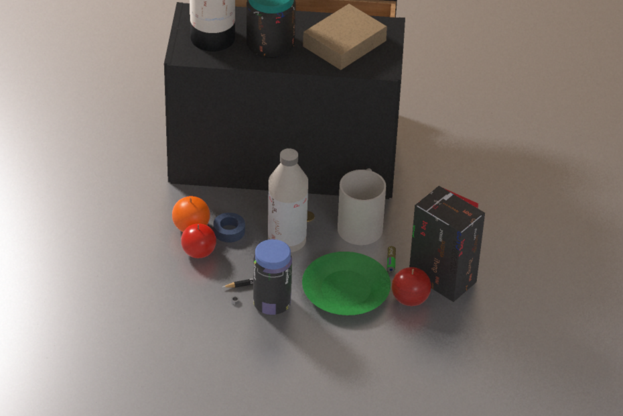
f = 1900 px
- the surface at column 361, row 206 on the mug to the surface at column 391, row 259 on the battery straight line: 0.3 feet
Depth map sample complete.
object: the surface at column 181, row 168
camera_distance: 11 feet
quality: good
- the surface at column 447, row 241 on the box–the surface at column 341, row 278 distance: 0.7 feet
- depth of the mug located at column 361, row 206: 10.6 feet
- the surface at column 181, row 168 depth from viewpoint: 11 feet
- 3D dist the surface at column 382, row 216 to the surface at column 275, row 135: 0.8 feet
